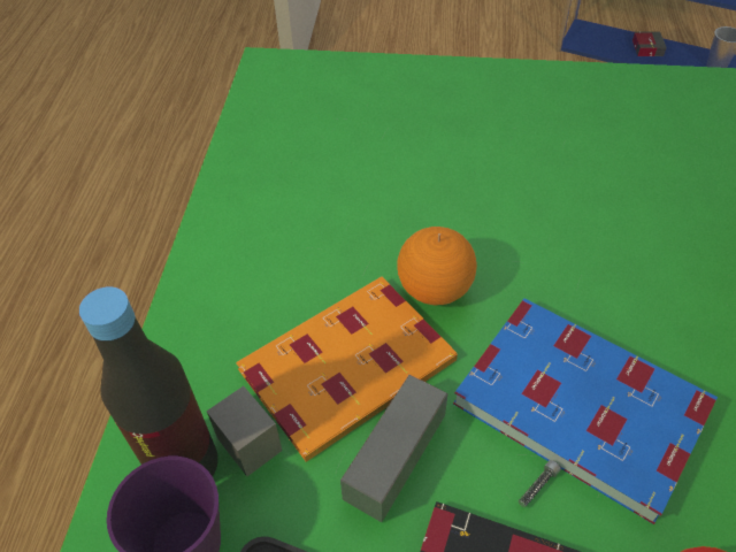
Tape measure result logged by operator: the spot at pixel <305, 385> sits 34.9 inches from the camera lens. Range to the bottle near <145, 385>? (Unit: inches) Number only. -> 25.9
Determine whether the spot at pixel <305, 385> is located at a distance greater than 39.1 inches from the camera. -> no
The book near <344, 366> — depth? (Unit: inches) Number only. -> 35.6
